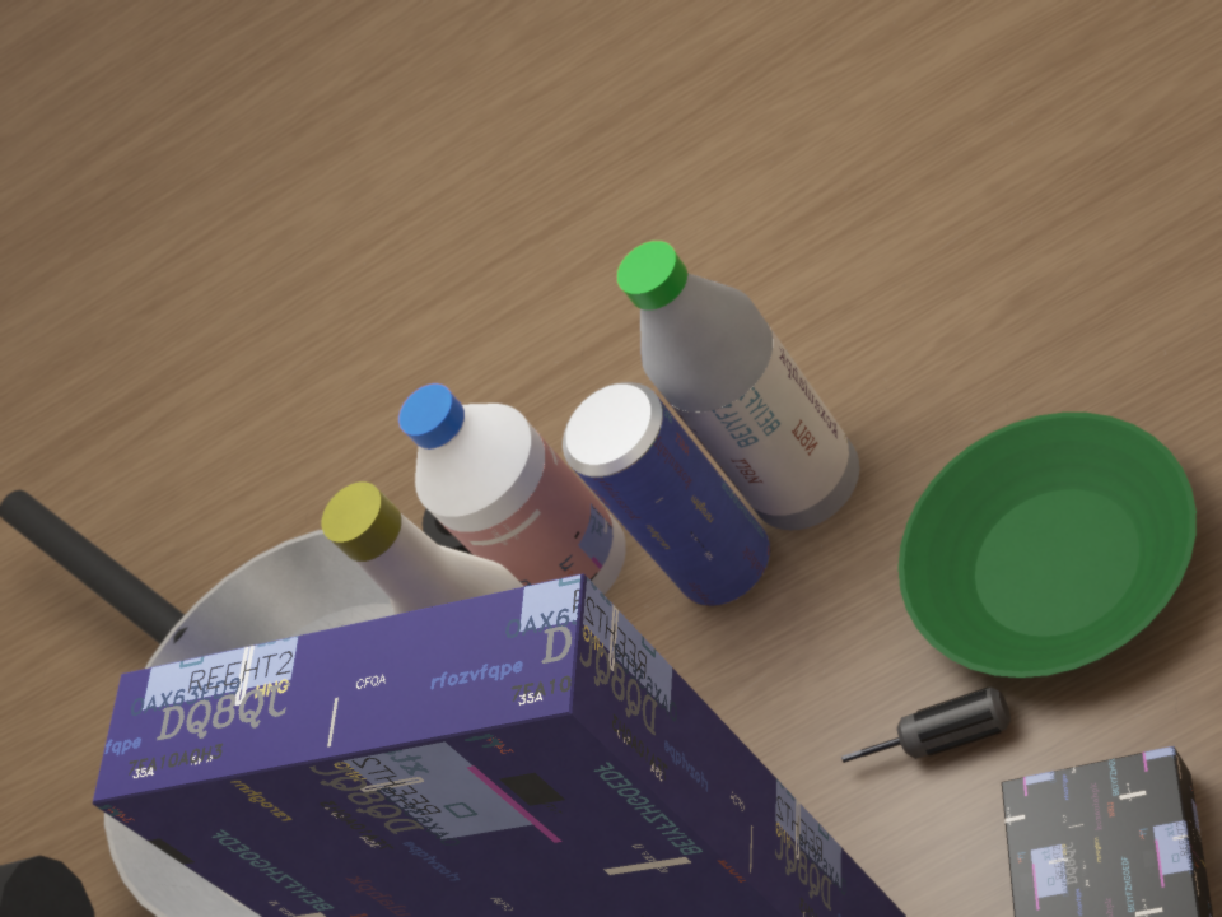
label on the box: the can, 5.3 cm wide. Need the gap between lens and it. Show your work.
True span = 5.3 cm, as given
Opposite edges: (626, 529), (708, 461)
Span in pixels = √((708 - 626)² + (529 - 461)²) = 107 px
Focal length ≈ 2140 px
Distance from the camera = focal length × true span / span in pixels = 2140 × 5.3 / 107 = 106.0 cm
